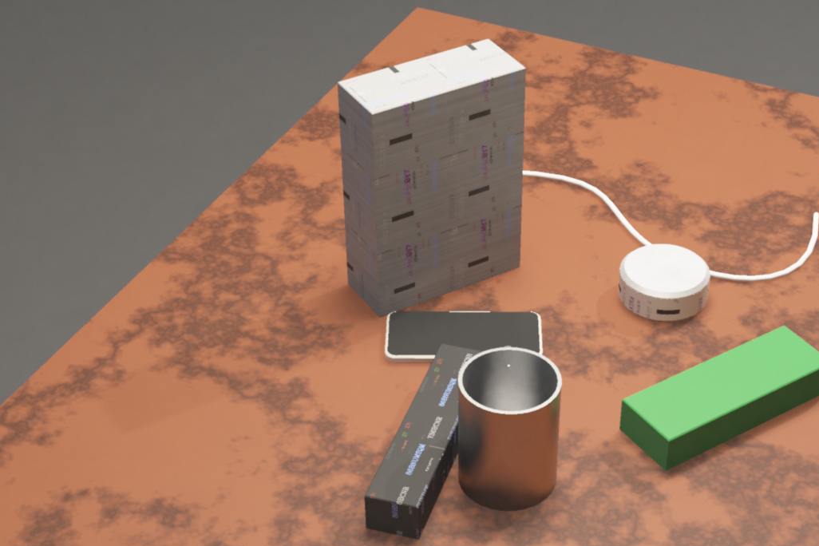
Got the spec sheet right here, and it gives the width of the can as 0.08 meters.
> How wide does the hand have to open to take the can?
0.08 meters
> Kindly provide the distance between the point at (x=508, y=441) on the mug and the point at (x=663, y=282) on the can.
0.3 meters
